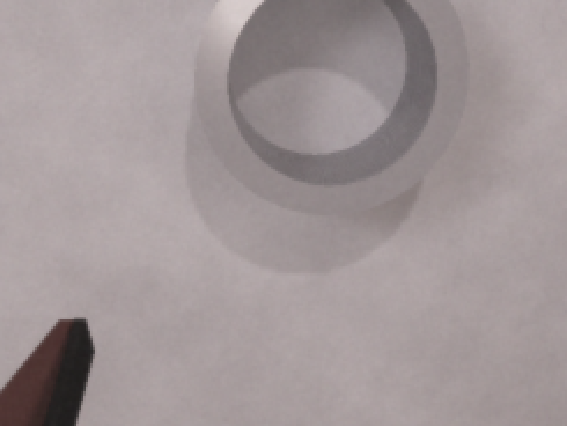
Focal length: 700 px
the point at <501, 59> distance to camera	30 centimeters
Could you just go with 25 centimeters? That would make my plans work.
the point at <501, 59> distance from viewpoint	30 centimeters
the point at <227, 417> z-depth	34.9 centimeters
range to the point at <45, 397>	11.3 centimeters
